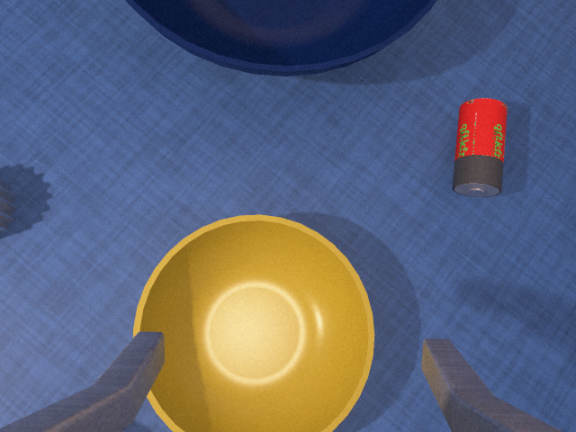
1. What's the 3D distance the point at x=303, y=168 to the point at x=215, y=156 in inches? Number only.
2
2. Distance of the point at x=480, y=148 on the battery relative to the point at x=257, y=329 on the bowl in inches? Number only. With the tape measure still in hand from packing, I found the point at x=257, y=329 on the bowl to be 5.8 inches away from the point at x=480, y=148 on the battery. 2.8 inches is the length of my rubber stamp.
5.8
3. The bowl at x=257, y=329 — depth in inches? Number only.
10.1
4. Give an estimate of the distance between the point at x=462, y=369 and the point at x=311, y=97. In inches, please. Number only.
7.9
